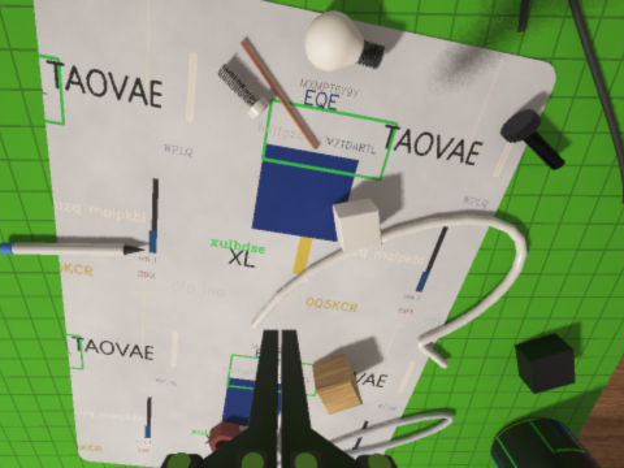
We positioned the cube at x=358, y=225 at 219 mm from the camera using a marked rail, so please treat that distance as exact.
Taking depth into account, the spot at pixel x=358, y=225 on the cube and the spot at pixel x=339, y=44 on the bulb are 103 mm apart.
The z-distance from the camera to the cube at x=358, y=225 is 219 mm.
